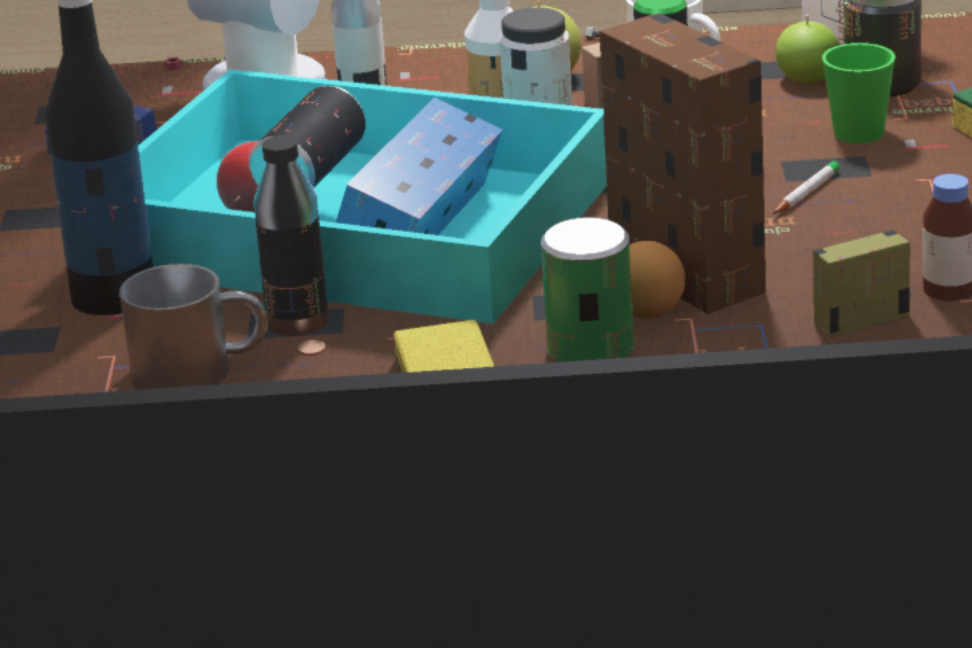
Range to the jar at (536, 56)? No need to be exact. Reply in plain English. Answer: The jar at (536, 56) is at a depth of 270 centimeters.
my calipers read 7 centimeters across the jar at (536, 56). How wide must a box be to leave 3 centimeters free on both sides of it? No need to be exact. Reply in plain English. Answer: That comes to 13 centimeters.
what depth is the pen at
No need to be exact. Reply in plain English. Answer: The distance between the lens and the pen is 272 centimeters.
